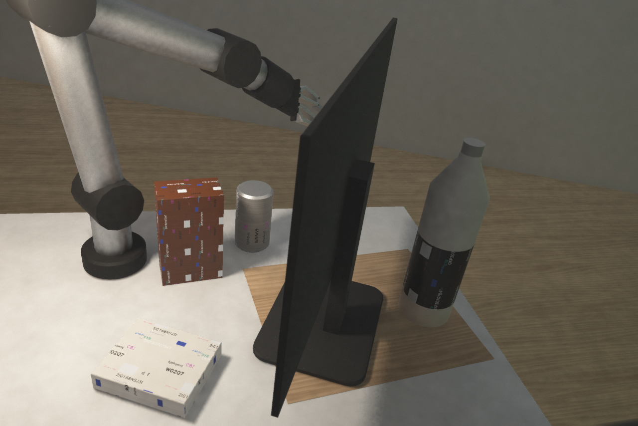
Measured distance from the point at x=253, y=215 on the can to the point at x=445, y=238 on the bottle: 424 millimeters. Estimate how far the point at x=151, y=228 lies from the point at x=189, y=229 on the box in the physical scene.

260 millimeters

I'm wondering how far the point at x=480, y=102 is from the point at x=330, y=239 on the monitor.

3508 millimeters

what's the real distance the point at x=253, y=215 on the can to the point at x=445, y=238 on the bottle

424 millimeters

